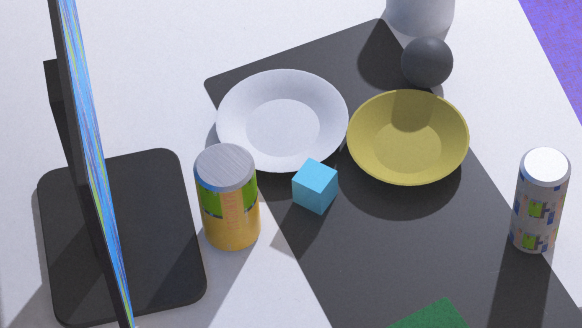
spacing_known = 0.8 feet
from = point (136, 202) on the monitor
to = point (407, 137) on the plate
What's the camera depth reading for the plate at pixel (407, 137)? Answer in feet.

around 3.7 feet

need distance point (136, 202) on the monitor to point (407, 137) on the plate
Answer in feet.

0.8 feet

